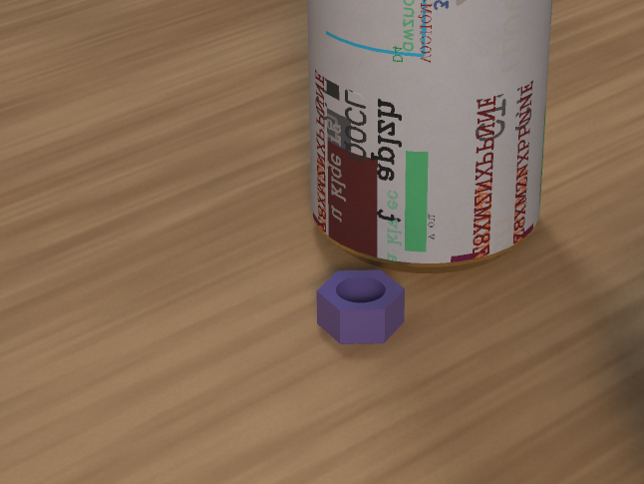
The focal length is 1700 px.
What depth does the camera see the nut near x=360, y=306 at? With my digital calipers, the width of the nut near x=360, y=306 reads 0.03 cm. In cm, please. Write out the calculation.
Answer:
0.03 cm can't be right, so I'll go by the picture.
Actual size ≈ 1.8 cm
Endpoints: (317, 306), (404, 306)
Size in the image = 404 - 317 = 87 px
Distance = focal length * actual size / size in the image = 1700 * 1.8 / 87 = 35.2 cm
